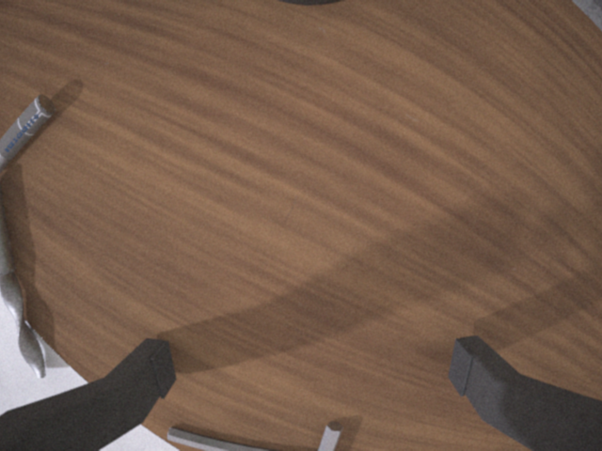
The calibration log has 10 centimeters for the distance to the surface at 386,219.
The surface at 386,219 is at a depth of 10 centimeters.
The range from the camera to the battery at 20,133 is 8.7 centimeters.
